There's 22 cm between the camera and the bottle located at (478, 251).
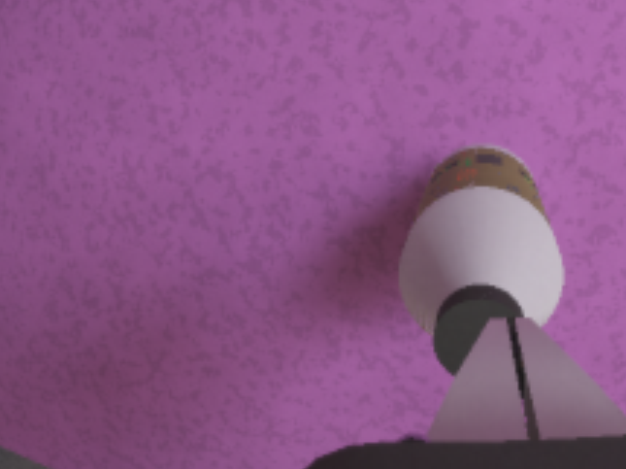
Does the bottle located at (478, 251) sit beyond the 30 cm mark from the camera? No.
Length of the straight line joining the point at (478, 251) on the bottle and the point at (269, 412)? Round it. 27 cm.
